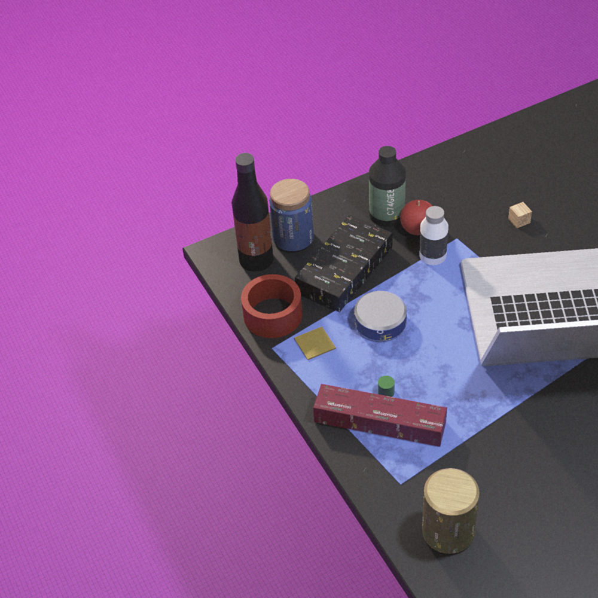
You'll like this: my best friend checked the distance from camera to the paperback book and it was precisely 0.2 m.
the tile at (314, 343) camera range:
1.9 m
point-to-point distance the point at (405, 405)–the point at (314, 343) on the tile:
0.2 m
